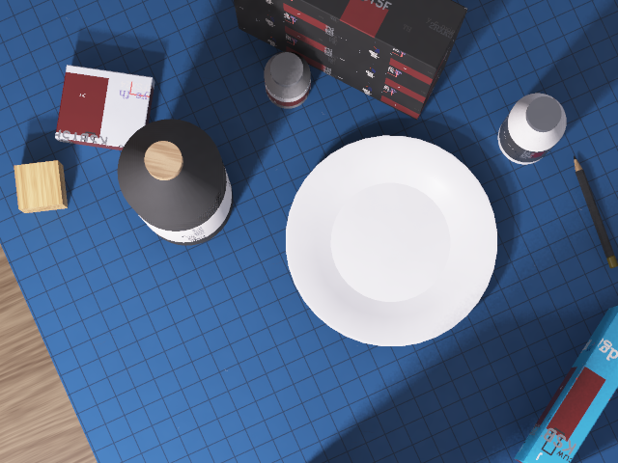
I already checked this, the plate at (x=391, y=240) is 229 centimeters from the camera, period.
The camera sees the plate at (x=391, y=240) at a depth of 229 centimeters.
